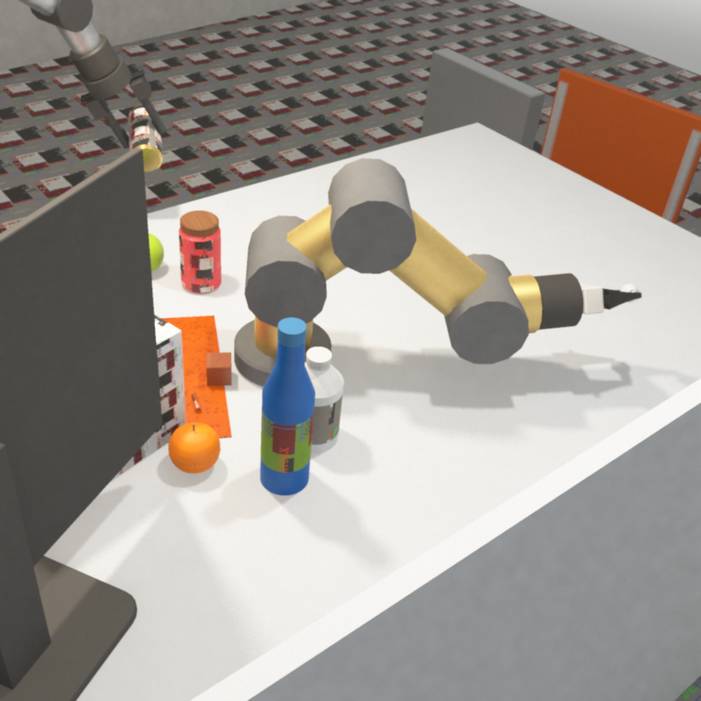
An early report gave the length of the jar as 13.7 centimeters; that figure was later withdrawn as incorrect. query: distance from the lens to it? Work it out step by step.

Actual size ≈ 12.7 cm
Endpoints: (198, 210), (201, 293)
Size in pixels = sqrt((201 - 198)^2 + (293 - 210)^2) = 83 px
Focal length ≈ 850 px
Distance = focal length * actual size / size in pixels = 850 * 12.7 / 83 = 130.1 cm
